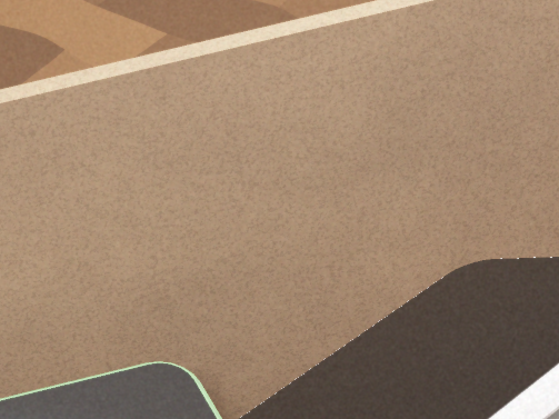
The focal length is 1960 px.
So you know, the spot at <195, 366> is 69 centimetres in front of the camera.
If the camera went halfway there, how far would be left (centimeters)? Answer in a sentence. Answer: Going by the figure you gave, it's 34.5 centimetres.
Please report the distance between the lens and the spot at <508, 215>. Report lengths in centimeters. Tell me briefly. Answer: 67.9 centimetres from the camera.
